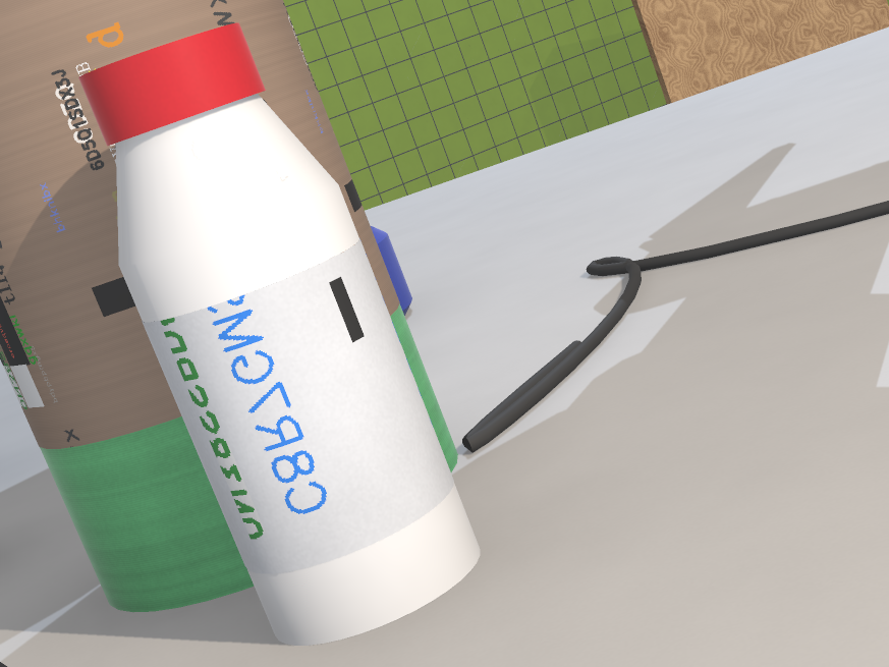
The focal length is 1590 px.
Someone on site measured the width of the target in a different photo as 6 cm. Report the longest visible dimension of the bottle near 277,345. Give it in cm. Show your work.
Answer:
Depth ≈ 28.3 cm
Opposite edges: (158, 46), (386, 623)
Apparent size = sqrt((386 - 158)^2 + (623 - 46)^2) = 620 px
Real size = depth * apparent size / focal length = 28.3 * 620 / 1590 = 11.0 cm
